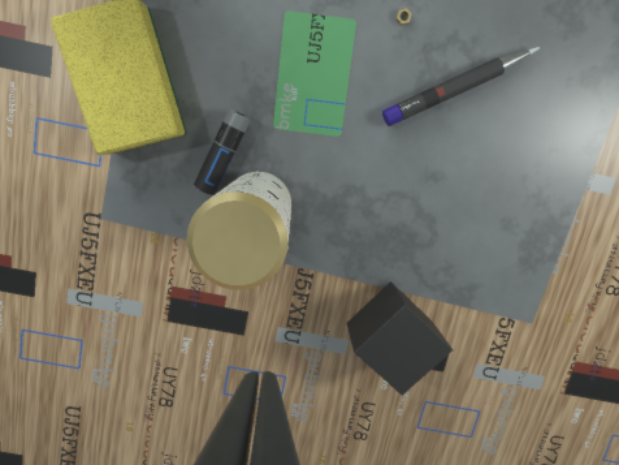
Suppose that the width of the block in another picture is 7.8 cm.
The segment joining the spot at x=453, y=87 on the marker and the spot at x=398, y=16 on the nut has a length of 6.6 cm.
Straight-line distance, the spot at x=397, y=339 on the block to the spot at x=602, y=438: 25.4 cm.
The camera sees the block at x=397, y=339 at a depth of 32.4 cm.
